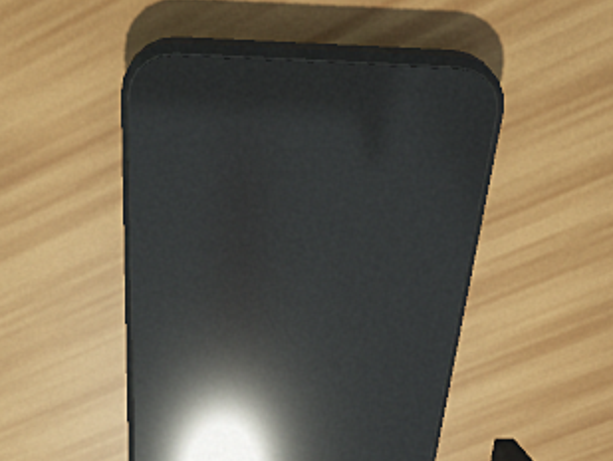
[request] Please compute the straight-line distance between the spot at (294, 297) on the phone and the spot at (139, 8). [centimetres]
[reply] 6.8 cm
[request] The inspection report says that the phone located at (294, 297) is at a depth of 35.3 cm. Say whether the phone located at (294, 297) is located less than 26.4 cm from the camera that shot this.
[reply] no
